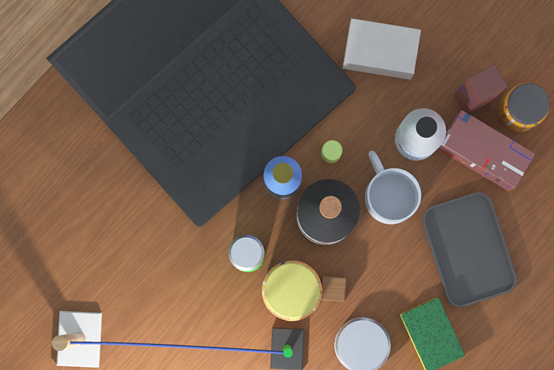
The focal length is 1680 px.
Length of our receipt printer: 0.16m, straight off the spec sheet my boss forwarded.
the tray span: 0.16m
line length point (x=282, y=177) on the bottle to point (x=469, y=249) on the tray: 0.35m
